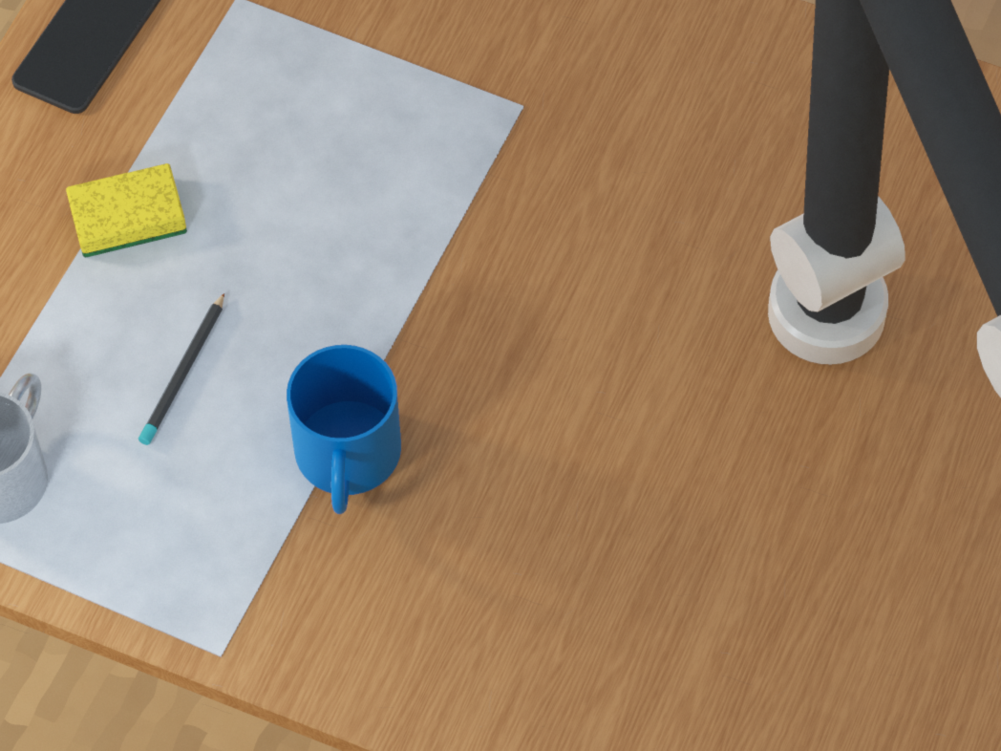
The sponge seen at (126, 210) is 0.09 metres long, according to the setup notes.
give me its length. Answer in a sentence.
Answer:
The longest visible dimension of the sponge seen at (126, 210) is 0.09 metres.
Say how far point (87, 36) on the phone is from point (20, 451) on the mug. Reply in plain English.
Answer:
Straight-line distance, point (87, 36) on the phone to point (20, 451) on the mug: 0.41 metres.
